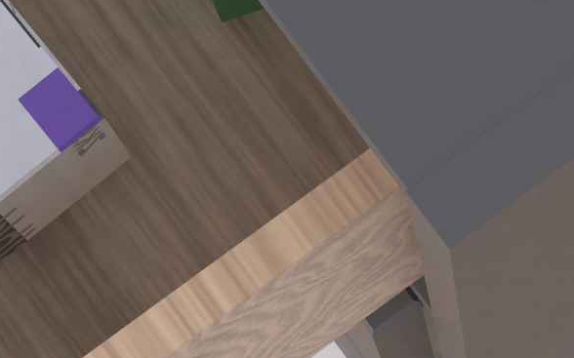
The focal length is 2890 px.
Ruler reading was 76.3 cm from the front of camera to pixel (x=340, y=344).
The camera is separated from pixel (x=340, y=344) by 76.3 cm.
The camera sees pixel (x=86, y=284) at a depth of 54.1 cm.
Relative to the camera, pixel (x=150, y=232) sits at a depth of 54.2 cm.
